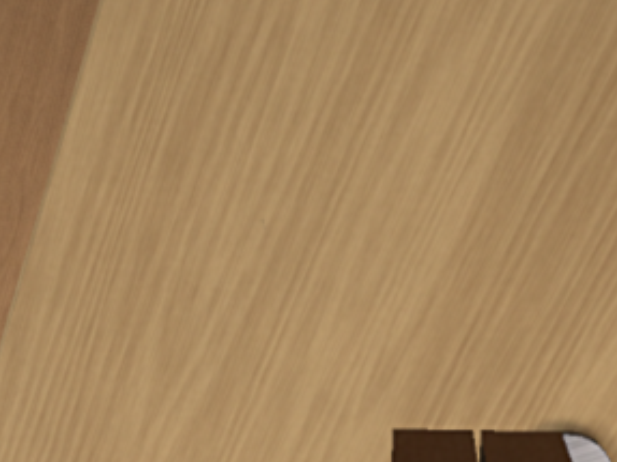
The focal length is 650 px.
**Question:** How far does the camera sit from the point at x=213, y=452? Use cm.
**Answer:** Around 17.2 cm

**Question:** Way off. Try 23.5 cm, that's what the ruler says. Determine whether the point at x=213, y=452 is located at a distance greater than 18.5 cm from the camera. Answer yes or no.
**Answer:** Yes

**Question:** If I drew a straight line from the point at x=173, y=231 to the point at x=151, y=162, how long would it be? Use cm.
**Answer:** Around 2.2 cm

